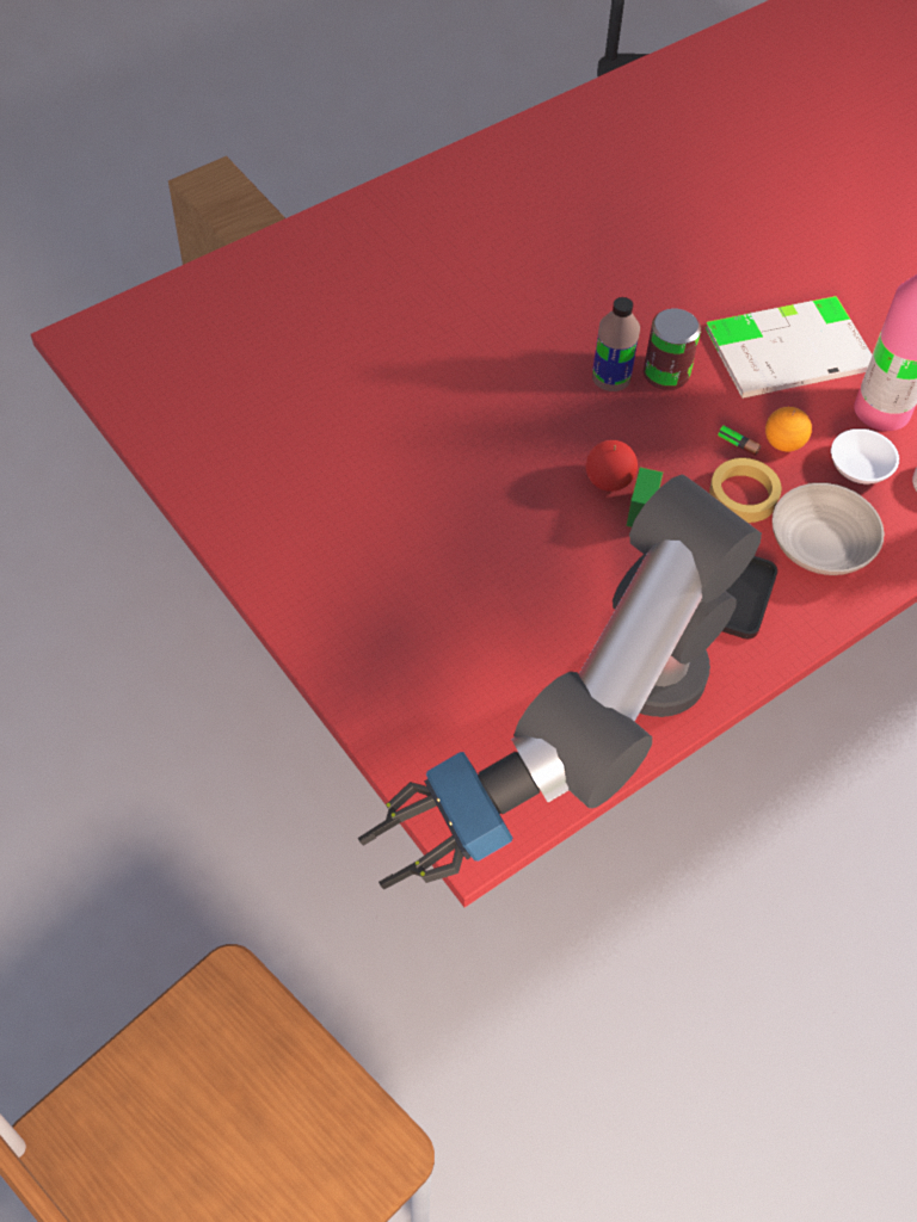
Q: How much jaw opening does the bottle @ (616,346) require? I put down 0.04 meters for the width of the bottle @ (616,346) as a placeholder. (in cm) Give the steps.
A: Depth ≈ 221.2 cm
Edges: (597, 340), (635, 347)
Span in pixels = √((635 − 597)² + (347 − 340)²) = 39 px
Focal length ≈ 1460 px
Real span = depth × span in pixels / focal length = 221.2 × 39 / 1460 = 5.9 cm
